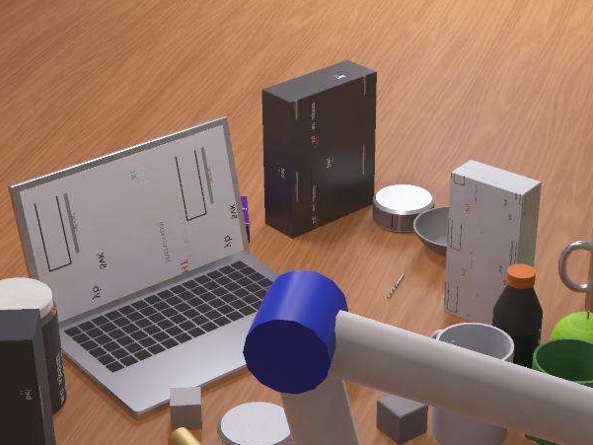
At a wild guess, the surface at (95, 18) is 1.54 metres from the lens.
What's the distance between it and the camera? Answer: It's 2.59 metres away.
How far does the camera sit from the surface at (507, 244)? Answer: Close to 1.55 metres.
